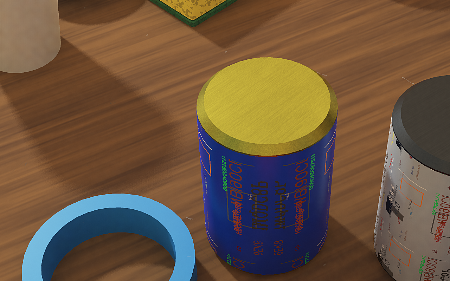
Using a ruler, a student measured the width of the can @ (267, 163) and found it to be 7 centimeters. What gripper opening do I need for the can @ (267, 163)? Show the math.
True size ≈ 7.0 cm, as given
No estimate is needed, so the answer is 7.0 cm.
